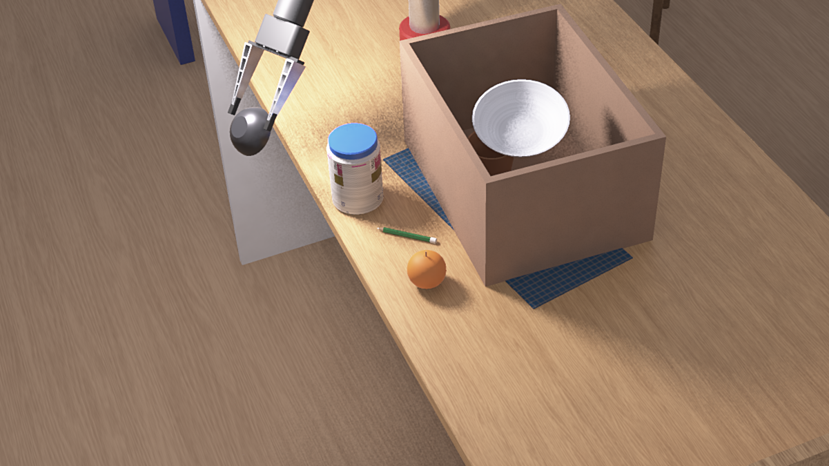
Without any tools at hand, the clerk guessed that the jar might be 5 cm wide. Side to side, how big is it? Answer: Approximately 9 cm.
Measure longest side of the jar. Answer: Approximately 15 cm.
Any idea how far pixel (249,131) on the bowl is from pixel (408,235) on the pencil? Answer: Approximately 32 cm.
